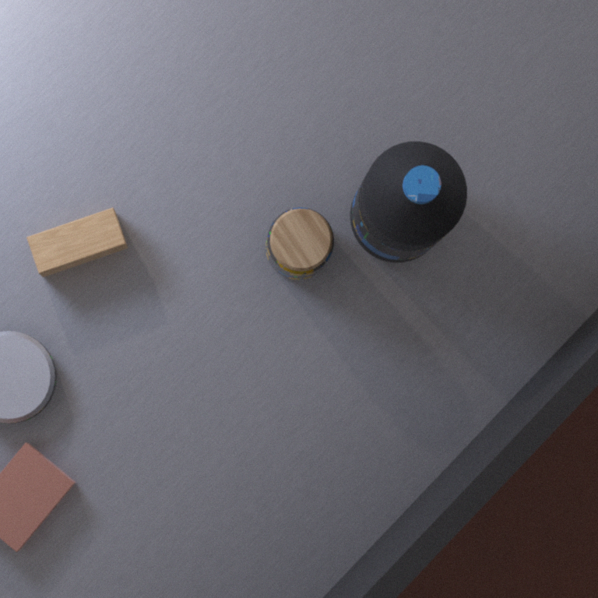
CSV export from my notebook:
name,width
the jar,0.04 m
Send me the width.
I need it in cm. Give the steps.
Real size: about 4.0 cm (as stated)
No estimate is needed, so the answer is 4.0 cm.
